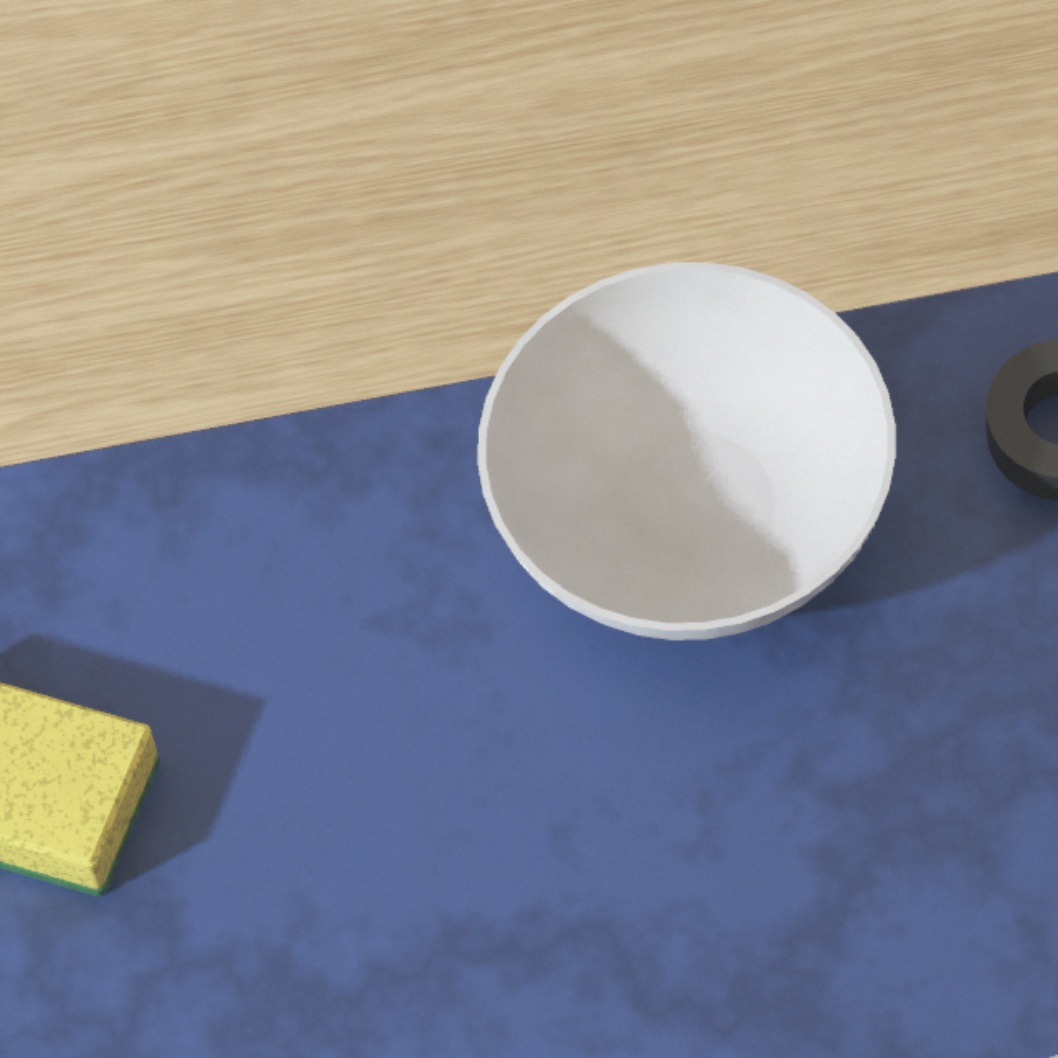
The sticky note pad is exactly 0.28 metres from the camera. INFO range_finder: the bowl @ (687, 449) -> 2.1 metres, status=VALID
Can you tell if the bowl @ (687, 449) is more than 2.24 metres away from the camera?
No
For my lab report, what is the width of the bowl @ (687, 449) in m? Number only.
0.13
